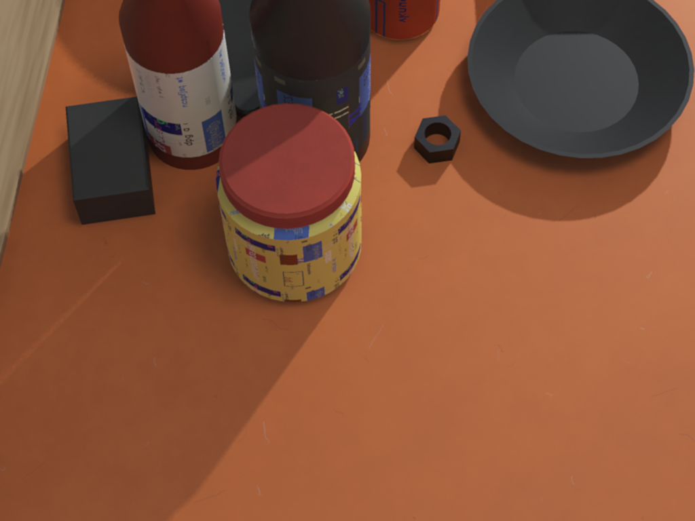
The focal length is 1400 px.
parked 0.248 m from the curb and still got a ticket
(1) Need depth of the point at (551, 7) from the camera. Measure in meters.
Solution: Approximately 0.922 m.
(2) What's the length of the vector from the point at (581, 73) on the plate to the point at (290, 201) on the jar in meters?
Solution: About 0.256 m, straight-line.
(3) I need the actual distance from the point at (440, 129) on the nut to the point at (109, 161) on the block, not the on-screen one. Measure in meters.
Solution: Estimated: 0.208 m.
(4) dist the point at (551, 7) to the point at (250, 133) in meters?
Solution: 0.259 m or so.
